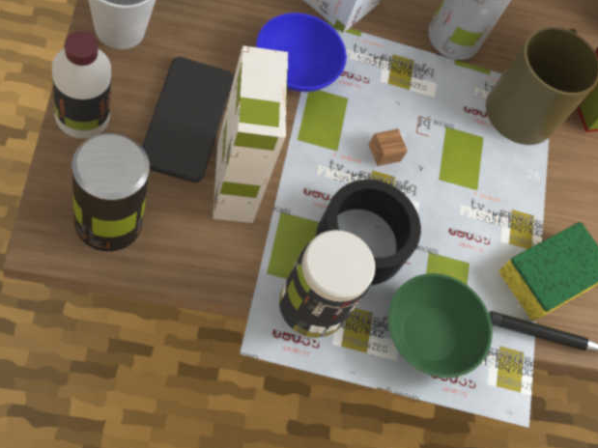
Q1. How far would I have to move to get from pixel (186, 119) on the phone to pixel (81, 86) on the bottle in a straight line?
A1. around 13.7 centimeters

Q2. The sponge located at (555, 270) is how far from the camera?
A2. around 91.7 centimeters

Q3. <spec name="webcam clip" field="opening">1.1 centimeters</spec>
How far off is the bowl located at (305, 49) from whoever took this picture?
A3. around 101.2 centimeters

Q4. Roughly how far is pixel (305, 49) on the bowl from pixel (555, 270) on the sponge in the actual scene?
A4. around 37.1 centimeters

